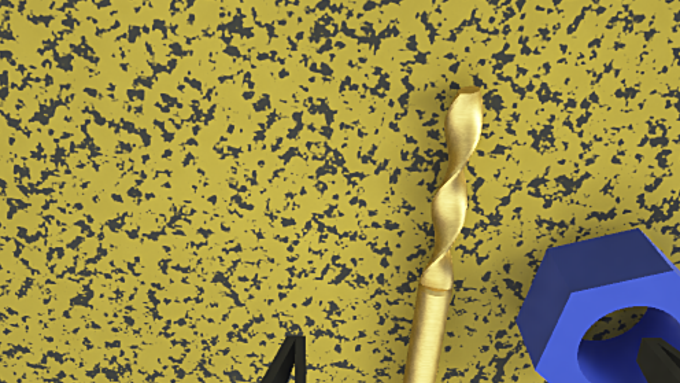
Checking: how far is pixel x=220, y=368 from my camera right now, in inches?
7.8
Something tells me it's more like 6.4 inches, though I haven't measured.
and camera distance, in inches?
7.8
